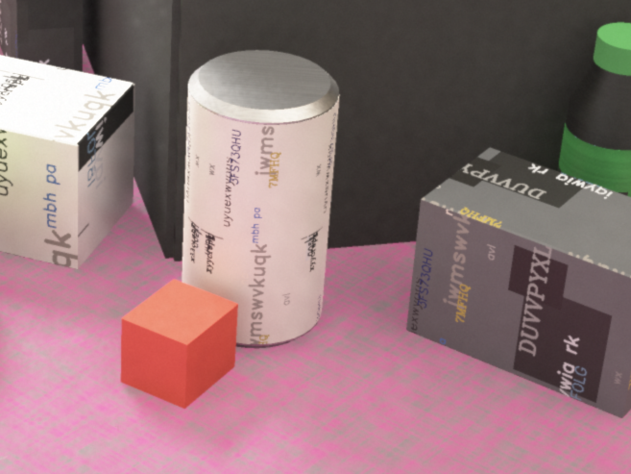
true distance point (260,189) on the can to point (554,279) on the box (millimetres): 134
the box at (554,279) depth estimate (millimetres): 849
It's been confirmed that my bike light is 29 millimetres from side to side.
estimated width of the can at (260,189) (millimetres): 64
